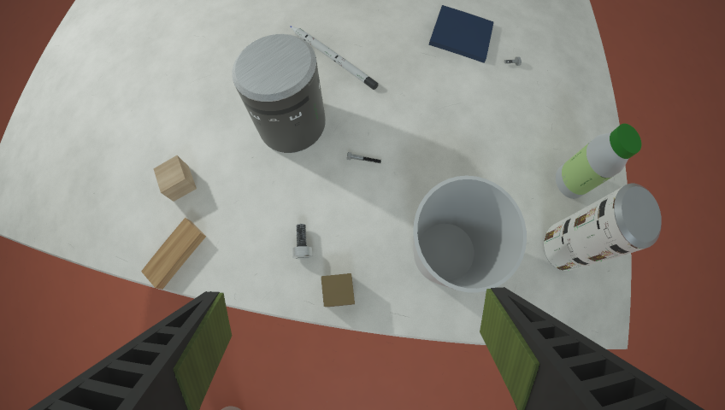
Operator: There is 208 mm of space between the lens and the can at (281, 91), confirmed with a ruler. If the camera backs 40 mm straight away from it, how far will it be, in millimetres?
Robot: 248 mm
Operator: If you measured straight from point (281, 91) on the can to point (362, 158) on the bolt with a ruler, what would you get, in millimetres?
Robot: 90 mm
